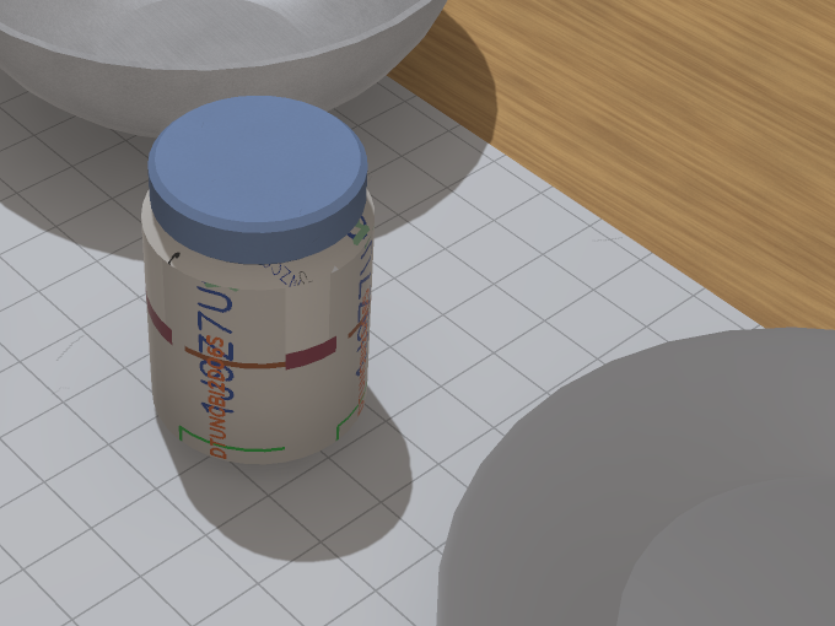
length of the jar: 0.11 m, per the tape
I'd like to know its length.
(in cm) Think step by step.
Physical size: about 11.0 cm (your figure)
So the length is 11.0 cm.
